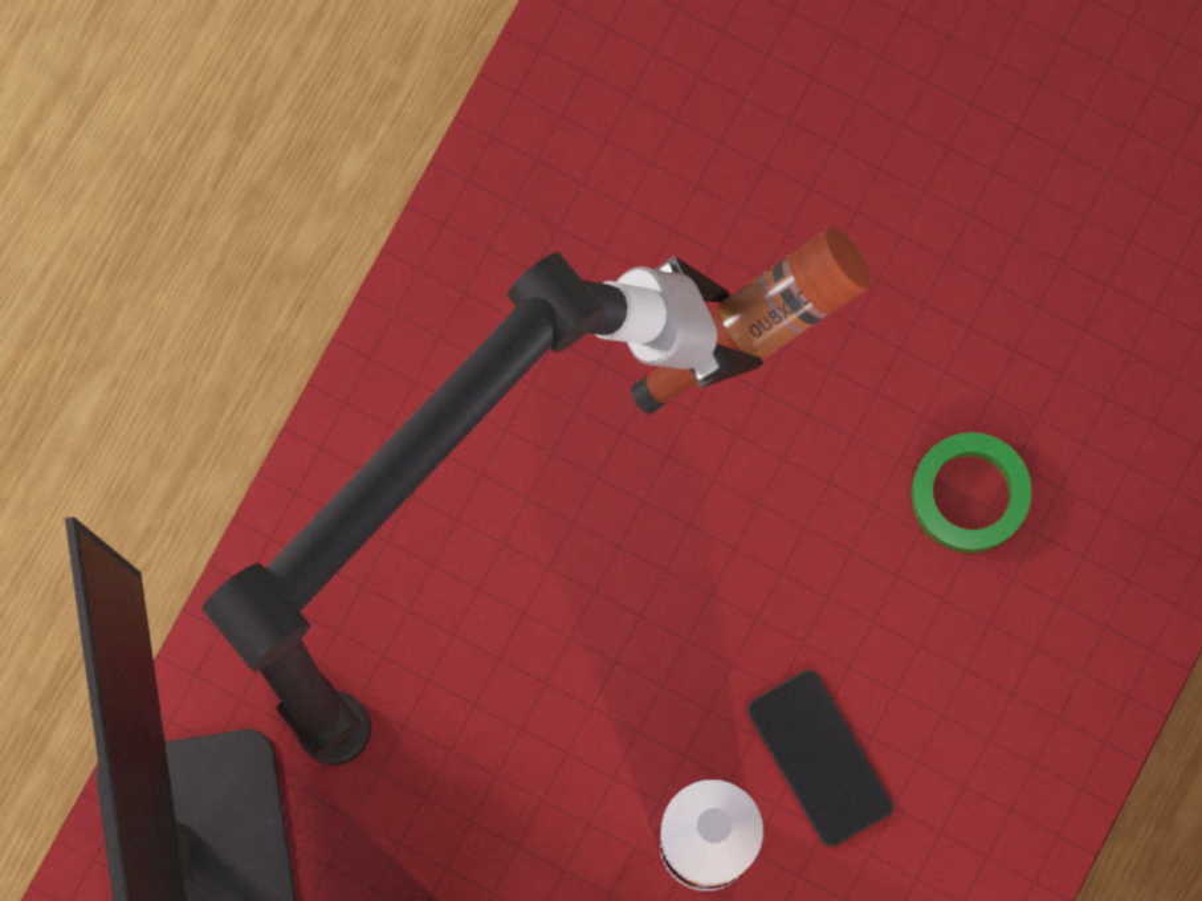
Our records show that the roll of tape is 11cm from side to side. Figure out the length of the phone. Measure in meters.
0.15 m

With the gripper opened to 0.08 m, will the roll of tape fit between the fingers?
no

